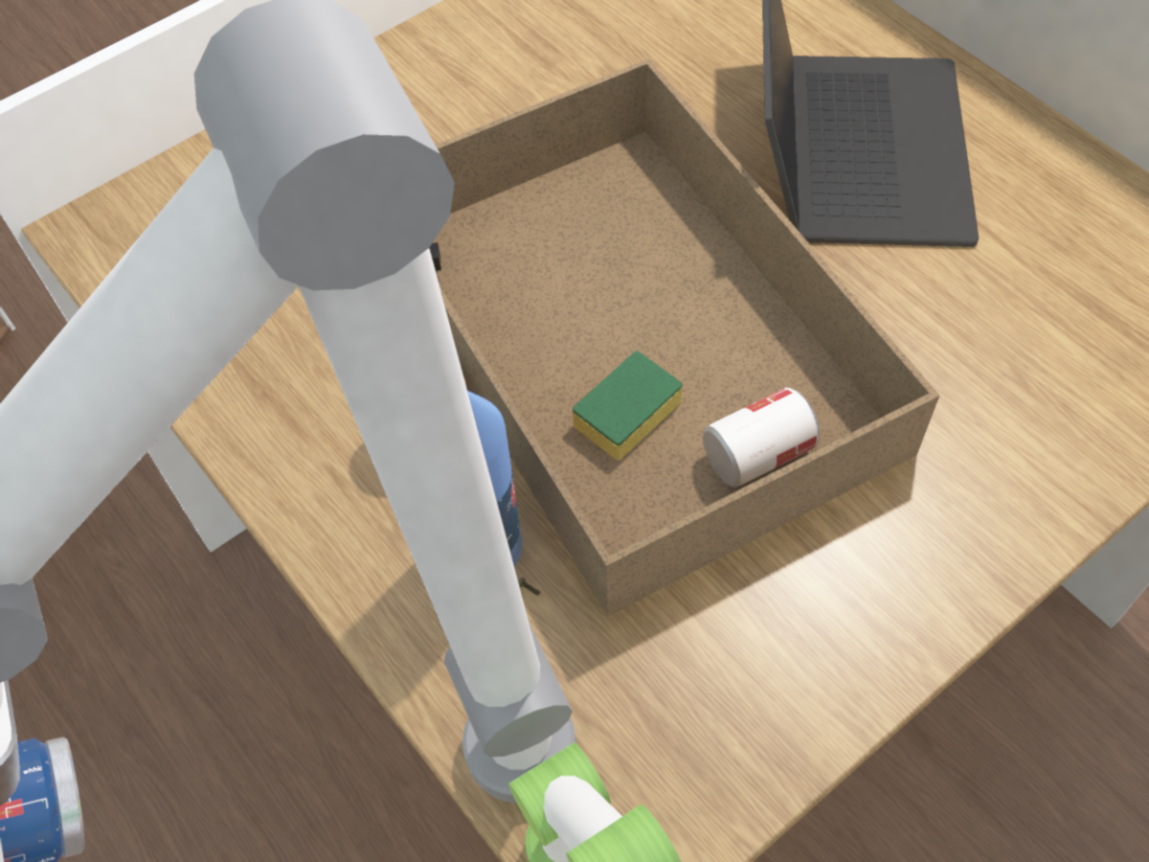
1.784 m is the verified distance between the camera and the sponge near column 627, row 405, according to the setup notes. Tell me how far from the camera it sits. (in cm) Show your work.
Distance from the camera = 178.4 cm (given)
So the depth is 178.4 cm.
